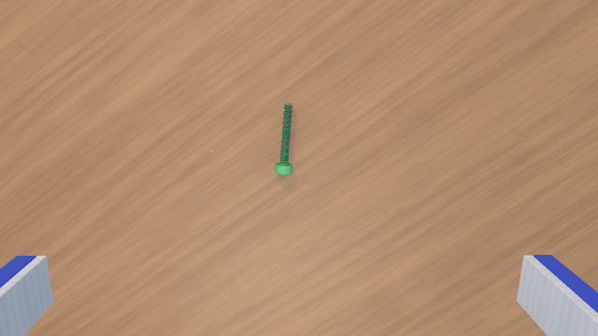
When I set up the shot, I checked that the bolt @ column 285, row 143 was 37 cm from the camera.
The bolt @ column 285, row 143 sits 37 cm from the camera.
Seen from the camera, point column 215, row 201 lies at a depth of 39.1 cm.
